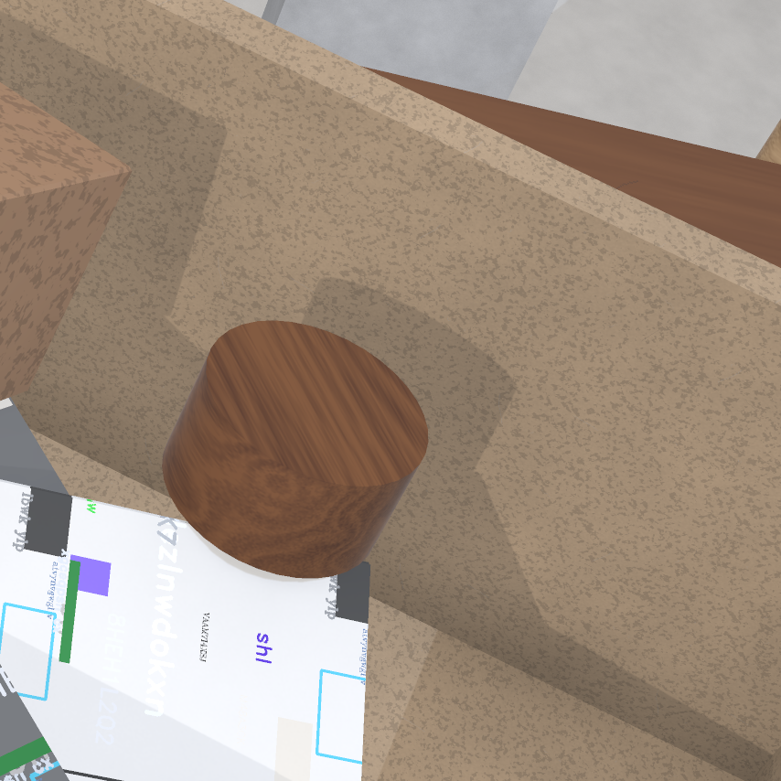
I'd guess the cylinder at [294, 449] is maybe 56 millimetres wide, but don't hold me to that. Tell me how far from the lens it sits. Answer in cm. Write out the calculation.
Physical span ≈ 5.2 cm
Edges: (190, 392), (394, 507)
Span in the image = √((394 - 190)² + (507 - 392)²) = 234 px
Focal length ≈ 2330 px
Distance = focal length × physical span / span in the image = 2330 × 5.2 / 234 = 51.8 cm
